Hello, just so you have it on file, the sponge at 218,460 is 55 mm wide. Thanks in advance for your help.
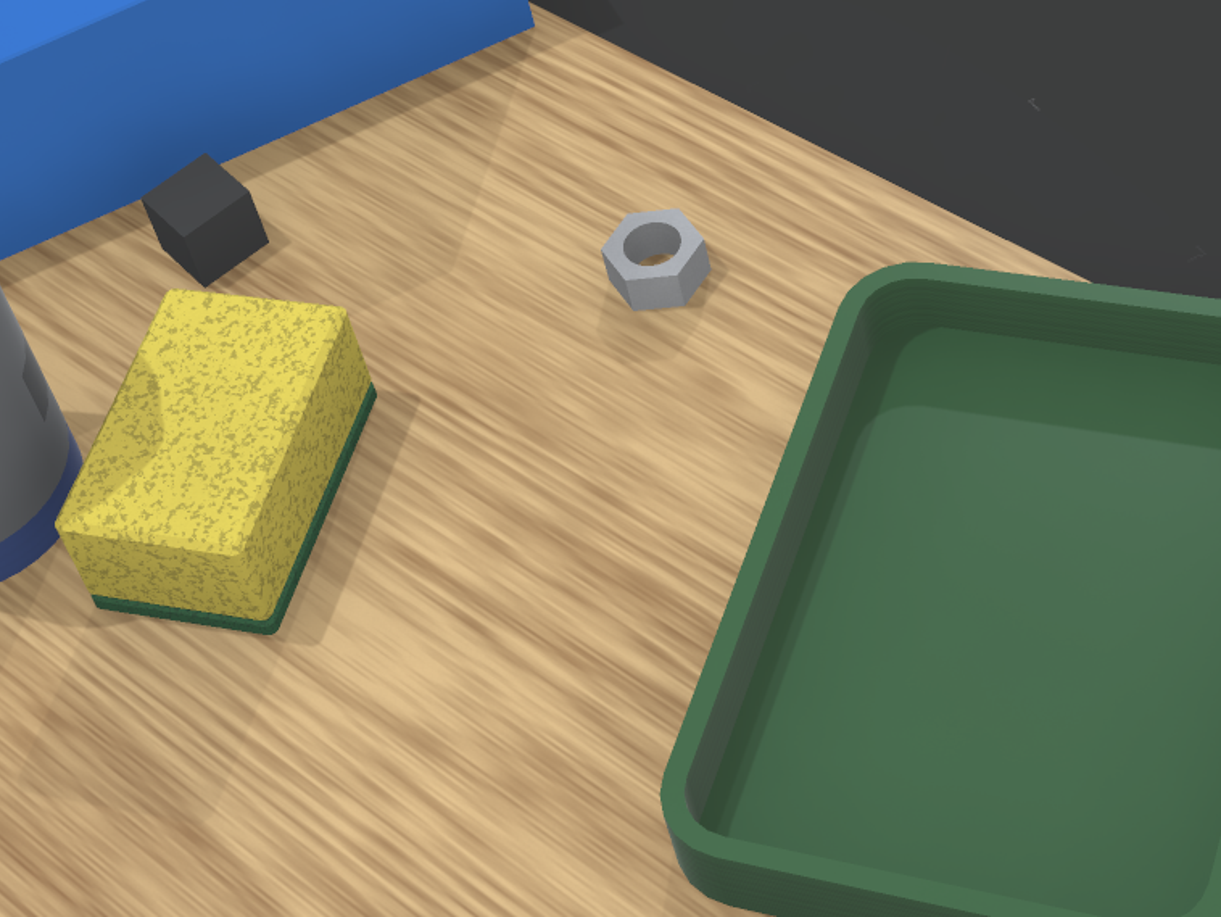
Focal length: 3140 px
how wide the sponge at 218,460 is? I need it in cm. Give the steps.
Physical size = 5.5 cm (given)
Answer: 5.5 cm
